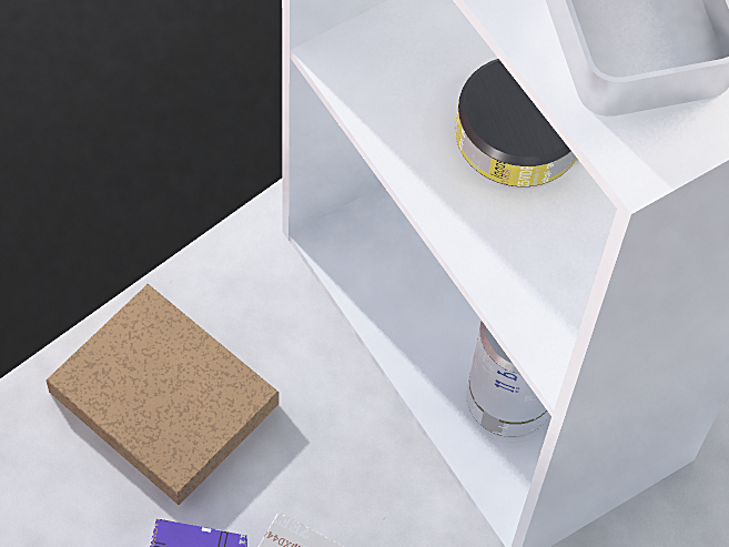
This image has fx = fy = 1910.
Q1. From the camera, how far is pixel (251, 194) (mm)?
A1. 2157 mm

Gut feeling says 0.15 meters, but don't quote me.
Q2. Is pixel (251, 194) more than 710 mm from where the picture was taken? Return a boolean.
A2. True

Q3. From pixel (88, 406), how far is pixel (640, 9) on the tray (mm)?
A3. 610 mm

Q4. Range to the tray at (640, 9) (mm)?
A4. 1000 mm

